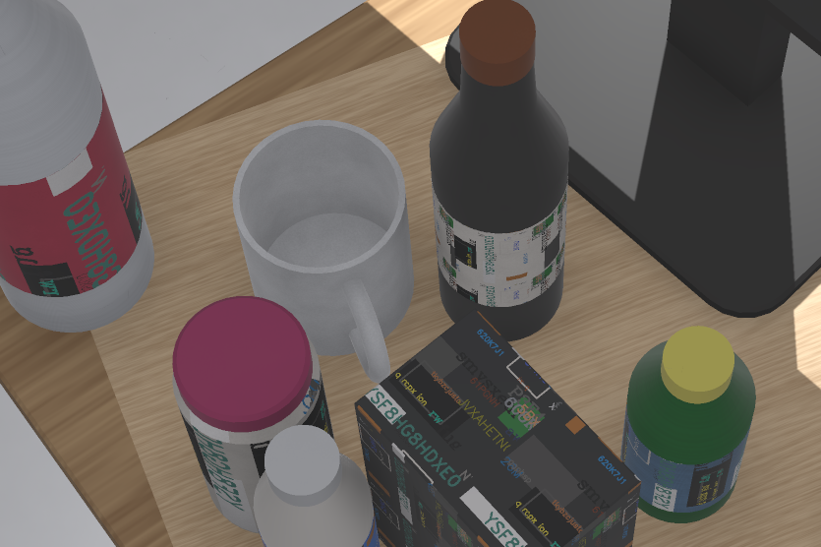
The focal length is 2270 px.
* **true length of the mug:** 11.6 cm.
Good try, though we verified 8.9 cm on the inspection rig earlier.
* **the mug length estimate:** 8.9 cm.
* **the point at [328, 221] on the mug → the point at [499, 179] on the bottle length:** 13.9 cm.
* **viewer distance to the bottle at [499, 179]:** 72.8 cm.
